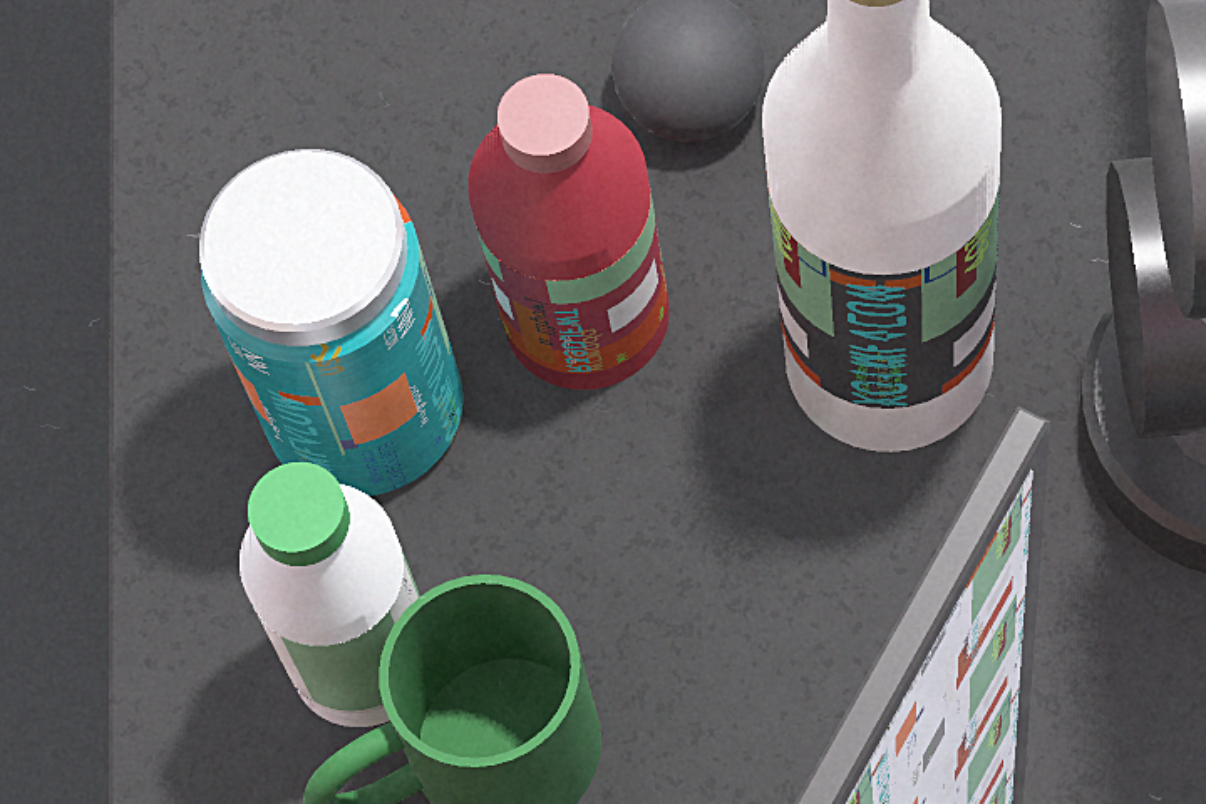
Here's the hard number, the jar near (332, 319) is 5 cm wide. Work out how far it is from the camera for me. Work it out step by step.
Real size ≈ 5.0 cm (given)
Opposite edges: (231, 356), (433, 289)
Size in the image = √((433 - 231)² + (356 - 289)²) = 213 px
Focal length ≈ 3470 px
Depth = focal length · real size / size in the image = 3470 · 5.0 / 213 = 81.5 cm
